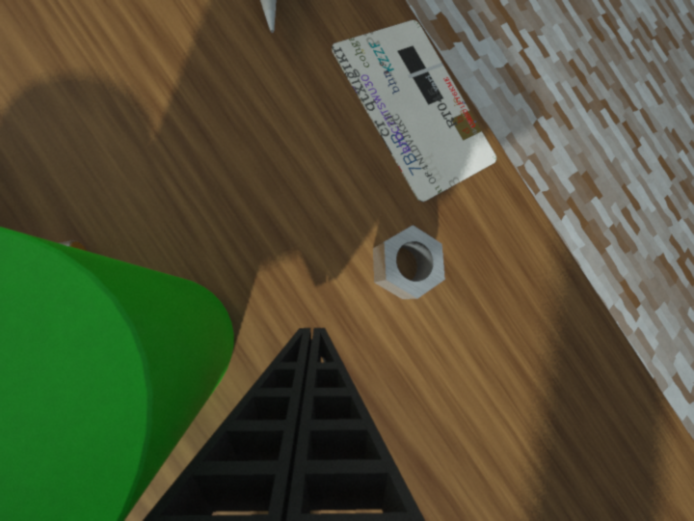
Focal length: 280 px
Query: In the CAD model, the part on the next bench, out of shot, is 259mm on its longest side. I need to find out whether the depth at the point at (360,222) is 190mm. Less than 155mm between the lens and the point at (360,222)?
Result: yep
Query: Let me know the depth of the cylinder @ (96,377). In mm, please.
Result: 33mm
